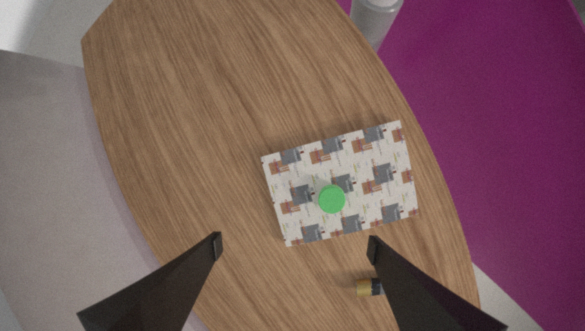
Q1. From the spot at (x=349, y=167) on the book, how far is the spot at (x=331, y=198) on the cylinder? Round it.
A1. About 0.06 metres.

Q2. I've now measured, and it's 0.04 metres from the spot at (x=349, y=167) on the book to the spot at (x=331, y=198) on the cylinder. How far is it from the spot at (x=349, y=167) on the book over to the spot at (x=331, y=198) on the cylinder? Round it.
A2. 0.04 metres.

